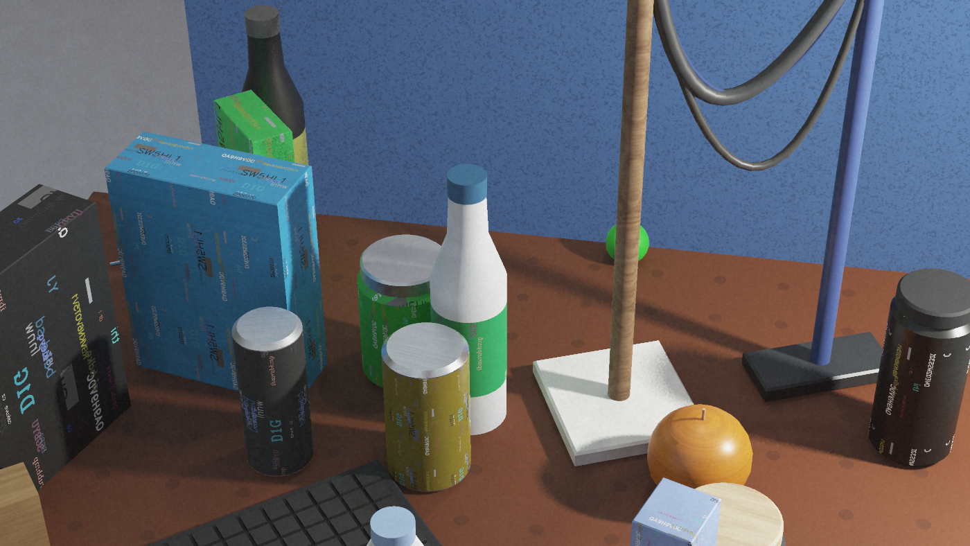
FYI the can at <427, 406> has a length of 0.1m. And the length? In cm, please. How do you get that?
Actual span: about 10.0 cm (your figure)
There's nothing to calculate: the length is 10.0 cm.
